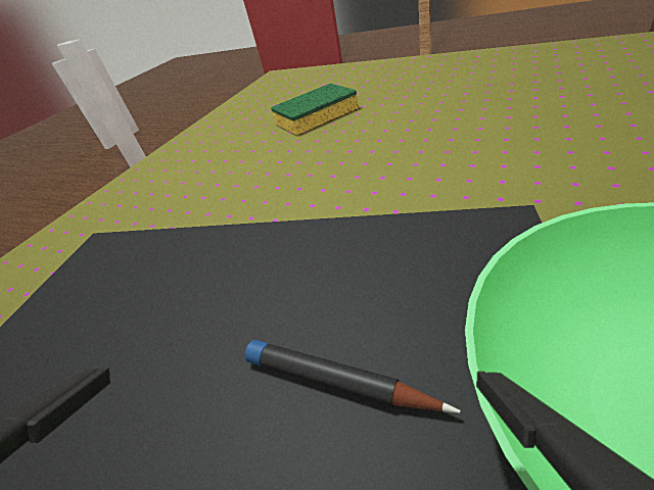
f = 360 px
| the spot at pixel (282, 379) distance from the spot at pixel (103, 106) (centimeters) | 218.4 |
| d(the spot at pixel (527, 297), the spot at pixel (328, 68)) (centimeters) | 62.5 |
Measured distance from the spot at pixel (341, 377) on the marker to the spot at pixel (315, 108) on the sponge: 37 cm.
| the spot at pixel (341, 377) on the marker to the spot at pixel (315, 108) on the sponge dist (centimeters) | 37 |
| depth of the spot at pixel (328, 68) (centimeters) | 68.8 |
